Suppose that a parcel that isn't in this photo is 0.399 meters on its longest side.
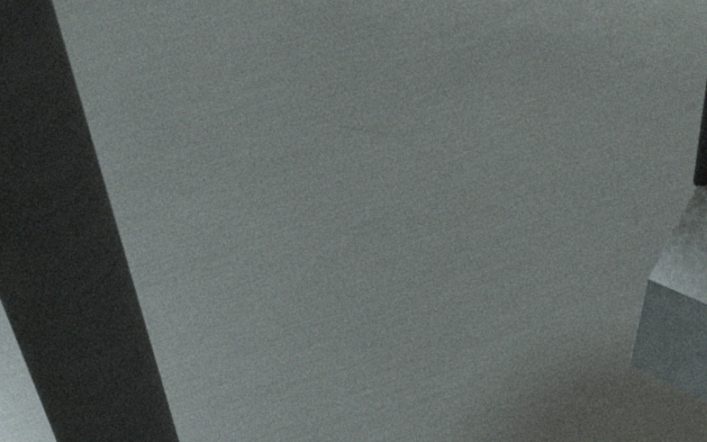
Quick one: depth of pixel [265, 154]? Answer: 0.443 meters
